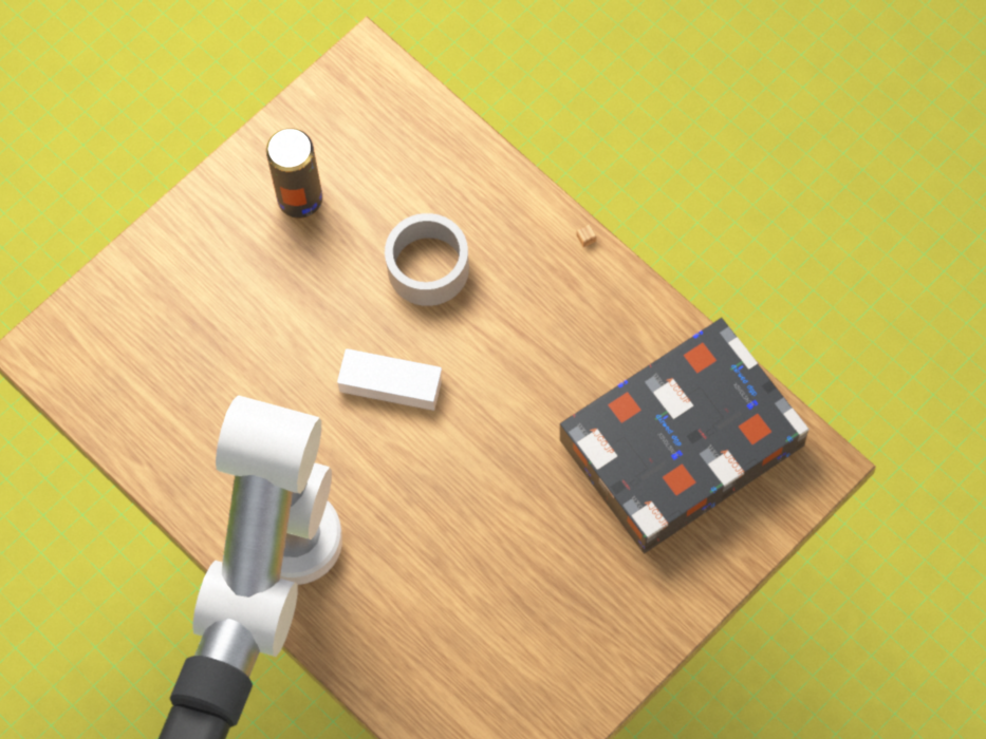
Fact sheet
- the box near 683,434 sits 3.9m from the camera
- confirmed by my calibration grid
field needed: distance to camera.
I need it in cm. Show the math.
Distance from the camera = 390.0 cm (given)
So the depth is 390.0 cm.
